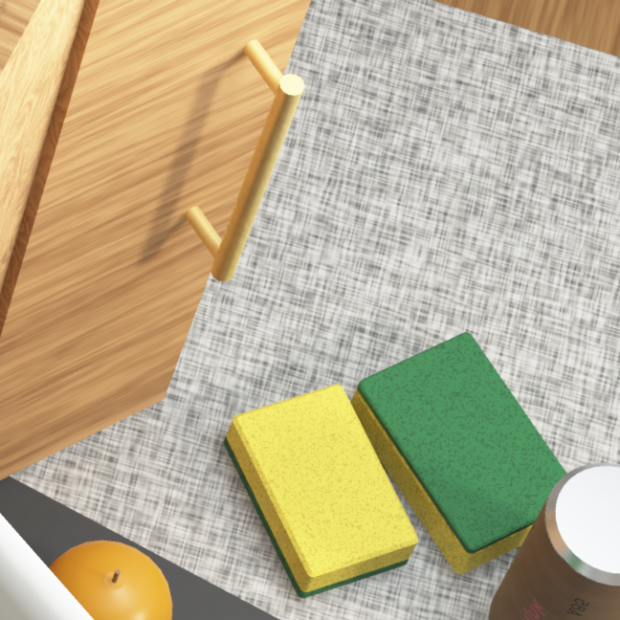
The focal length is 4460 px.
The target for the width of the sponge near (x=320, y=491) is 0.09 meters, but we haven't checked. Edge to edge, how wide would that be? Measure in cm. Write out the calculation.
Depth ~ 224.2 cm
Endpoints: (260, 519), (379, 461)
Size in pixels = sqrt((379 - 260)**2 + (519 - 461)**2) = 132 px
Real size = depth * size in pixels / focal length = 224.2 * 132 / 4460 = 6.6 cm
